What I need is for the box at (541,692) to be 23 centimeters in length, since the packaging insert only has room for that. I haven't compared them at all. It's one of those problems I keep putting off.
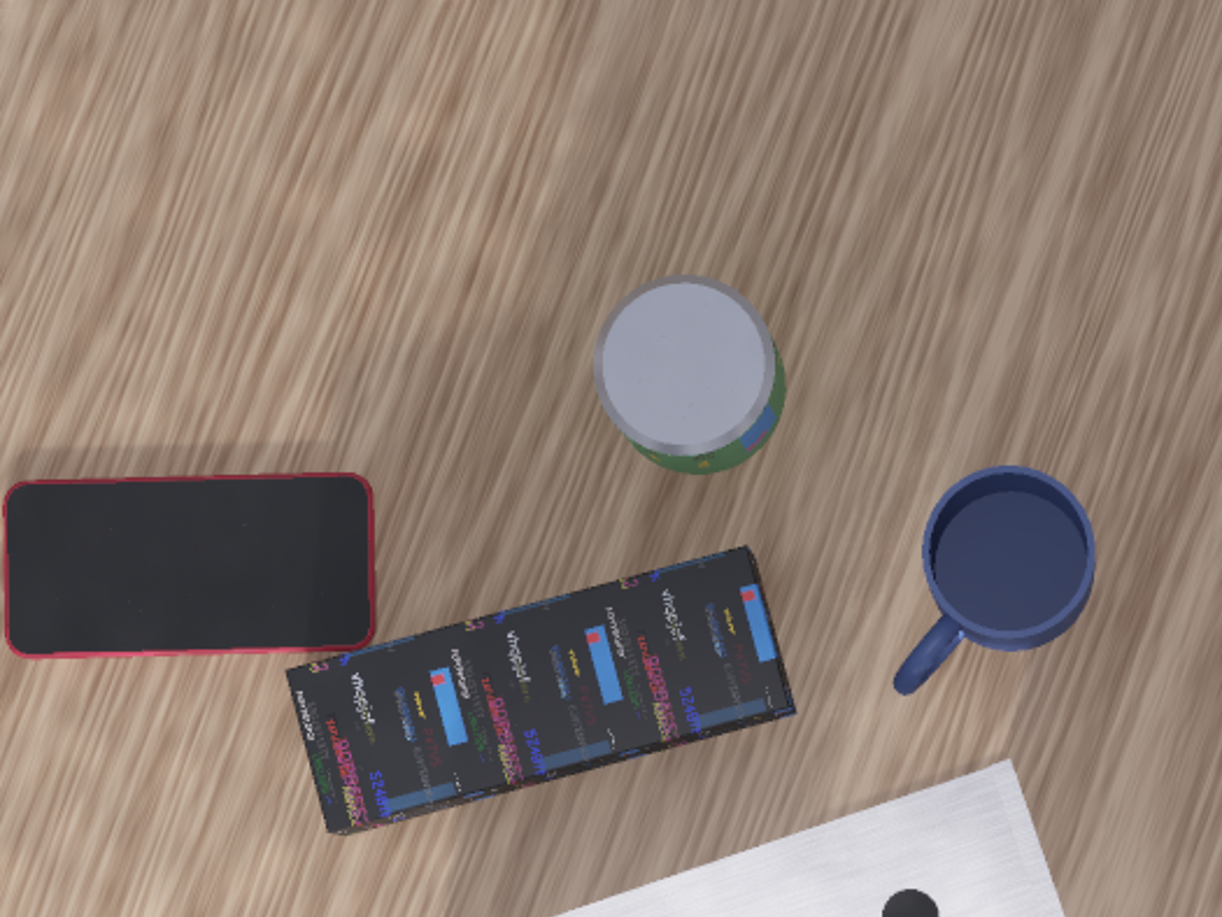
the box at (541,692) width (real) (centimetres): 7
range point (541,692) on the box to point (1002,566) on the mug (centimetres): 21
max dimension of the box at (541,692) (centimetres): 20
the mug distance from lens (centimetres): 277
